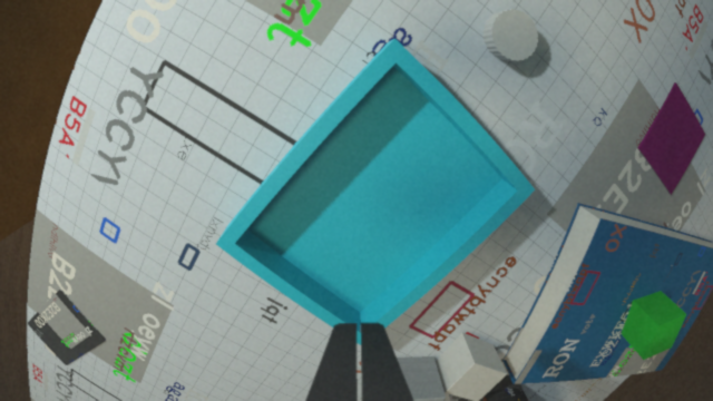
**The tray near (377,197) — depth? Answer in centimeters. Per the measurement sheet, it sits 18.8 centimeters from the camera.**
18.8 centimeters

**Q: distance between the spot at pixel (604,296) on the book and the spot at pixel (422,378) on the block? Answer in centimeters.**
13.1 centimeters

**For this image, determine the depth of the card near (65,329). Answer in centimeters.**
22 centimeters

